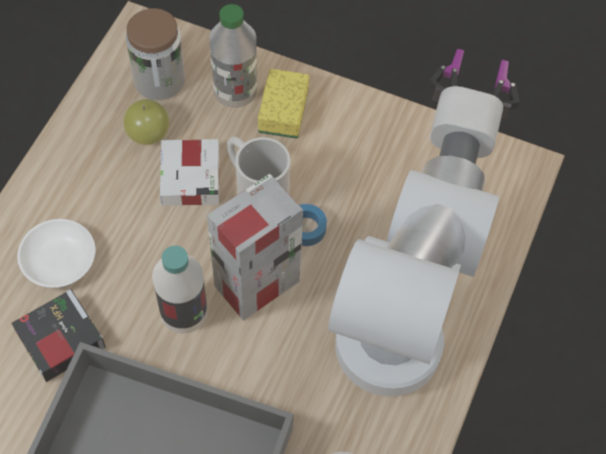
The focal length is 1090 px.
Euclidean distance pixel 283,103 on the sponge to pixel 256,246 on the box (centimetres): 32.1
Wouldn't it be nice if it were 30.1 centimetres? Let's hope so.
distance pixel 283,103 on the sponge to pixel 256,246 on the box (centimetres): 32.1
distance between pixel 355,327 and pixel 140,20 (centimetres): 57.7
